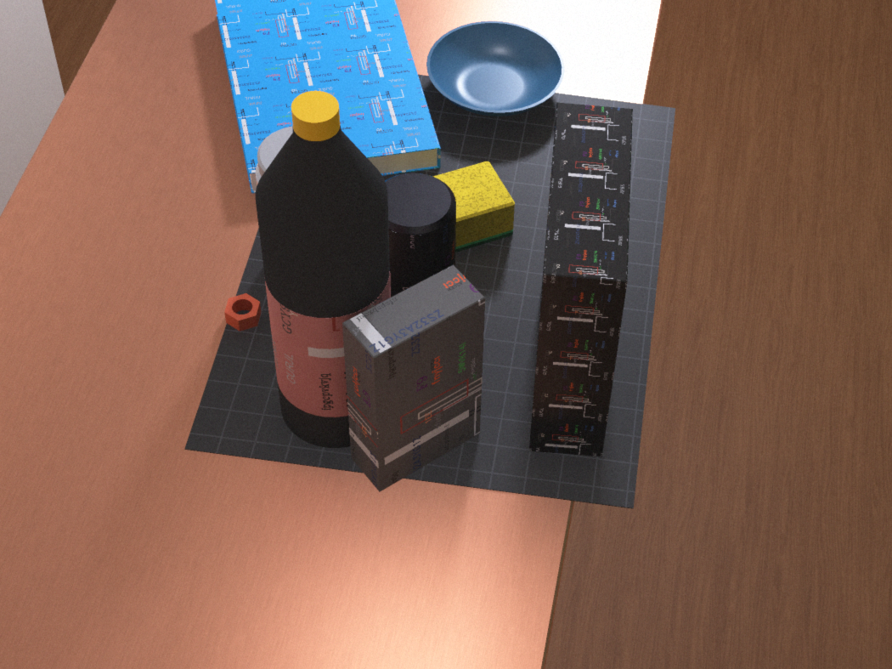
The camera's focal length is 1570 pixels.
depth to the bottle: 1046 millimetres.
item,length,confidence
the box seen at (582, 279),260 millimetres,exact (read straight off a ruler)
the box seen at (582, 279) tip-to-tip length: 260 millimetres.
